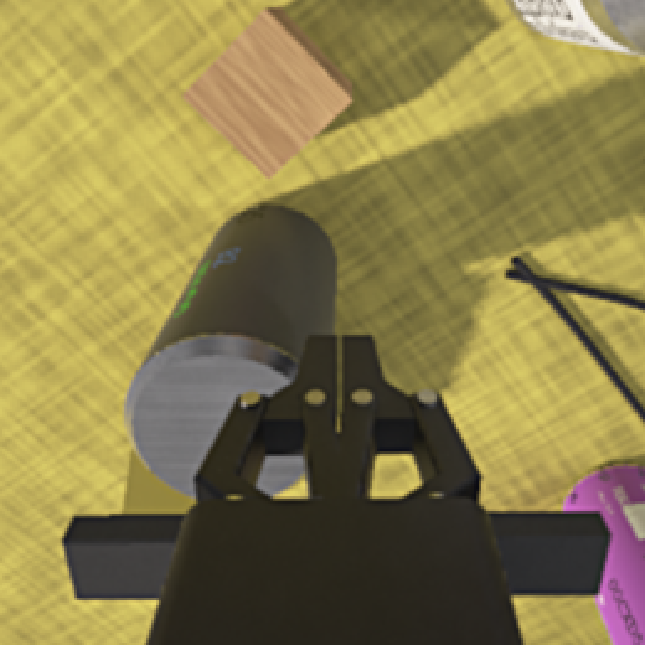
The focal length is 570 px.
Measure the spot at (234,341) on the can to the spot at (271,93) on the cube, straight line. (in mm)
approximately 96 mm
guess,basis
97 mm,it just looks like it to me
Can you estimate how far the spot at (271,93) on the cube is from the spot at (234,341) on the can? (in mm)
approximately 96 mm
